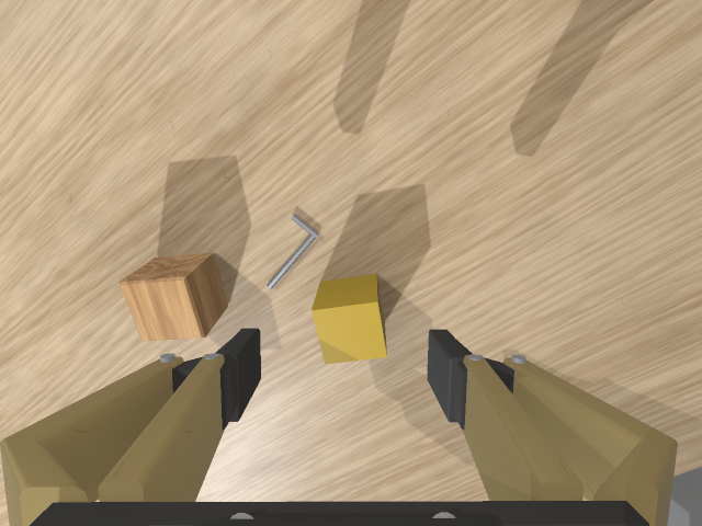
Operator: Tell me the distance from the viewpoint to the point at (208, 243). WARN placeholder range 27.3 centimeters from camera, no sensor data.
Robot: 20.8 centimeters.
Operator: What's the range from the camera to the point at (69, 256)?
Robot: 21.6 centimeters.
